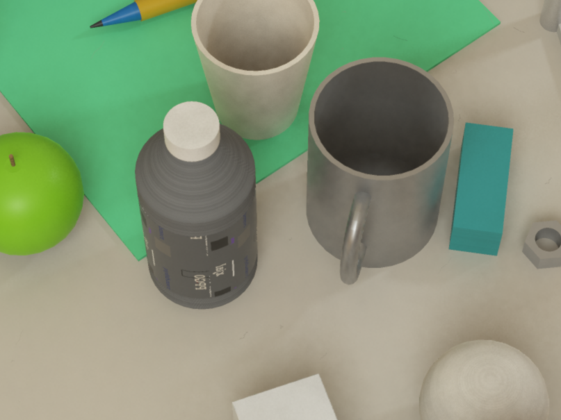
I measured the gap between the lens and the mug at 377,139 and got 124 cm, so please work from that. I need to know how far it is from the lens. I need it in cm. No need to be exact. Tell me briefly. According to the information above, 124 cm.
